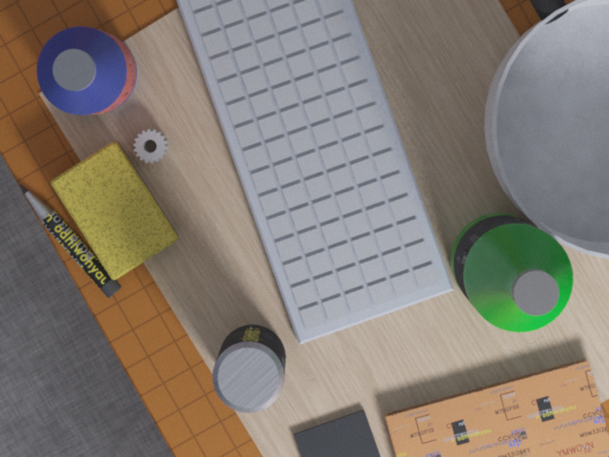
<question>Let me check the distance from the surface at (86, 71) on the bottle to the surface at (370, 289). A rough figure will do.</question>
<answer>0.3 m.</answer>
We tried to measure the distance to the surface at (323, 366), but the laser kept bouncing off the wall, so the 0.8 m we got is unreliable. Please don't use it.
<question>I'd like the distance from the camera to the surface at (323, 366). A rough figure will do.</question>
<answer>1.8 m.</answer>
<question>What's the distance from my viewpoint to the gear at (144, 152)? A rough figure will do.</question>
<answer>1.8 m.</answer>
